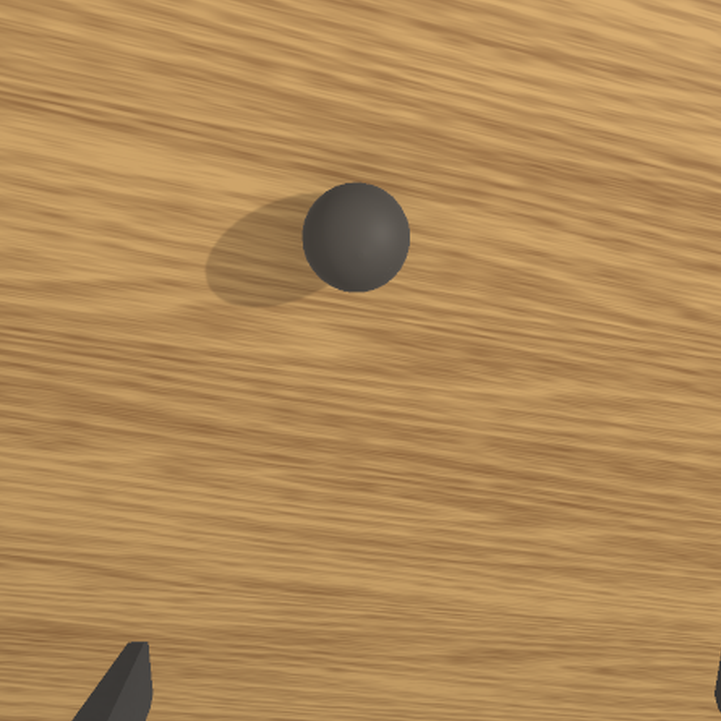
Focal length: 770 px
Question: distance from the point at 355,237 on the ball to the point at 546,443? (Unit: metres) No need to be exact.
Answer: 0.15 m.

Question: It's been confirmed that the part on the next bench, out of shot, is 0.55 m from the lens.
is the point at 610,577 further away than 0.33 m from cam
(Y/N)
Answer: Y.

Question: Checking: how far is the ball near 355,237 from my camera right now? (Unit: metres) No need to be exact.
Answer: 0.26 m.

